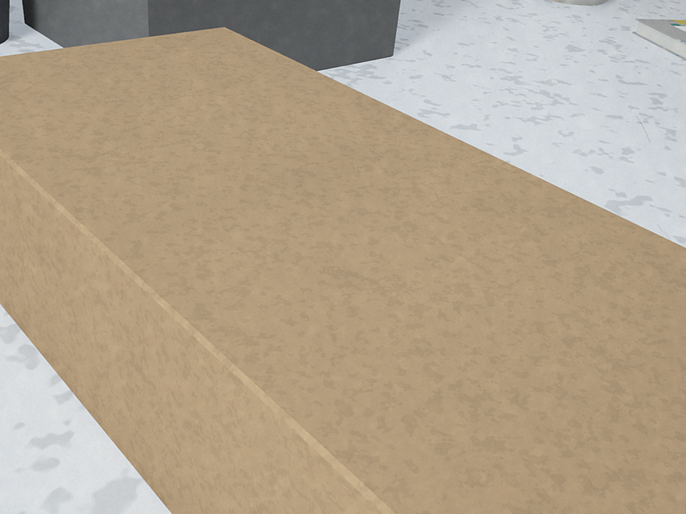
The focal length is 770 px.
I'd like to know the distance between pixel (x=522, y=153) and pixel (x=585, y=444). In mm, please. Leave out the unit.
244
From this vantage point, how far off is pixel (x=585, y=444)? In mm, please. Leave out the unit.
115
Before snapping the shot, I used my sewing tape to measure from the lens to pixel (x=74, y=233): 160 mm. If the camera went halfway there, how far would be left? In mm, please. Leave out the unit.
80
